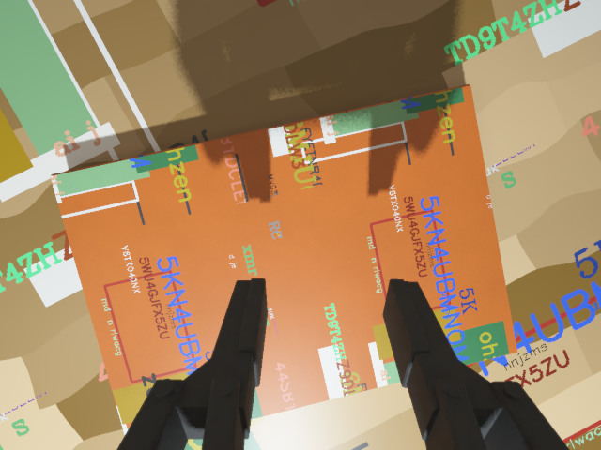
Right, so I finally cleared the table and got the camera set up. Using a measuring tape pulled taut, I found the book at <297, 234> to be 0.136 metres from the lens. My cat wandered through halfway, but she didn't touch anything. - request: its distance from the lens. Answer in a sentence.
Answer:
I'll go with the given 0.136 metres.
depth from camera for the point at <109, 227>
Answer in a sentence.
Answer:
It's 0.131 metres away.
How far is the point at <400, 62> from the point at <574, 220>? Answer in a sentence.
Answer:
I get 0.11 metres.
